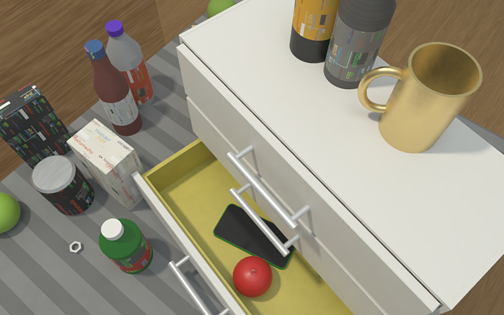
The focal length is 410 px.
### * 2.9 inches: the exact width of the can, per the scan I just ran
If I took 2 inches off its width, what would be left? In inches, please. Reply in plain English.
That comes to 0.9 inches.

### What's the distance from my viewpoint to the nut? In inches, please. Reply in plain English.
Depth: 29.3 inches.

